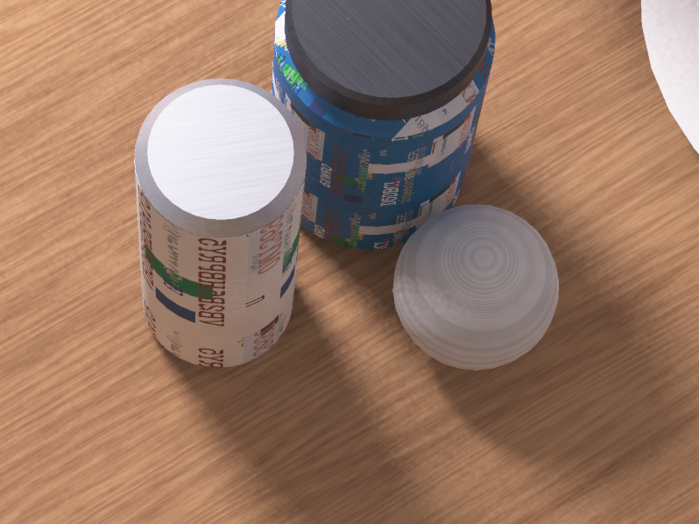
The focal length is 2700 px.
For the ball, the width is 5.6 cm.
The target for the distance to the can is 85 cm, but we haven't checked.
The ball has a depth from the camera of 89.9 cm.
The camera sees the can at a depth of 82 cm.
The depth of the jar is 84.8 cm.
